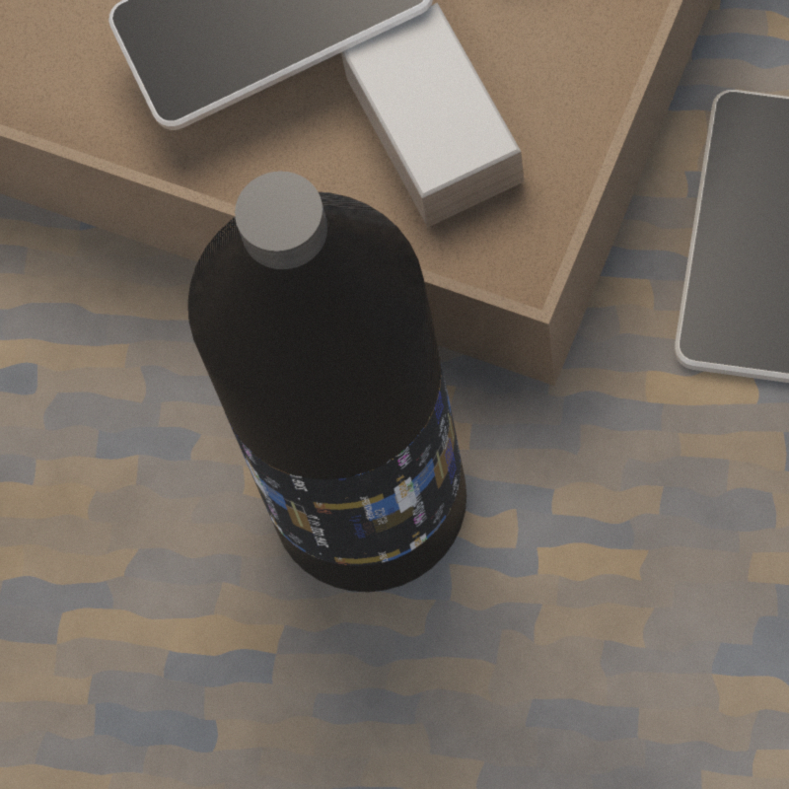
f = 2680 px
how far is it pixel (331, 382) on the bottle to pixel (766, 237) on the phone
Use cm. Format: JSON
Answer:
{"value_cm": 33.1}
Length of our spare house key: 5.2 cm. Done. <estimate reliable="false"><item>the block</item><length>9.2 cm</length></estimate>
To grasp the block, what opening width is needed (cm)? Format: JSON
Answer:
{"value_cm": 5.3}
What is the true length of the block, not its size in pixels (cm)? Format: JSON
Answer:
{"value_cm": 9.1}
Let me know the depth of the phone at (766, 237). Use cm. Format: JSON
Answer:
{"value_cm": 124.5}
